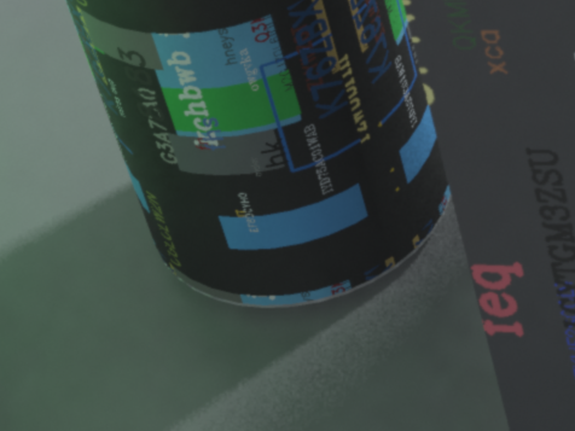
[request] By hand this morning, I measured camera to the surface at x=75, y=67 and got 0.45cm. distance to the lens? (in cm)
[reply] That 0.45cm doesn't fit this picture. I'd estimate 65.6cm.
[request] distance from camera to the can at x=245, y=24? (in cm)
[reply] 51.2cm from the camera.
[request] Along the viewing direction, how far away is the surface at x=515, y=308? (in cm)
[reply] The depth is 40.4cm.
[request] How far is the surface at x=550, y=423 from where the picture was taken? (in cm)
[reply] 42.3cm from the camera.
